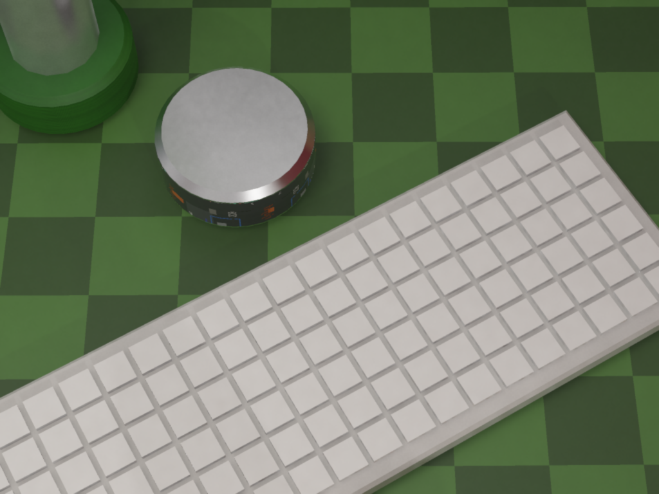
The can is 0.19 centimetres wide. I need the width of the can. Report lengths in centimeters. Roughly 8.4 centimetres. The 0.19 centimetres figure must have the wrong number or unit.
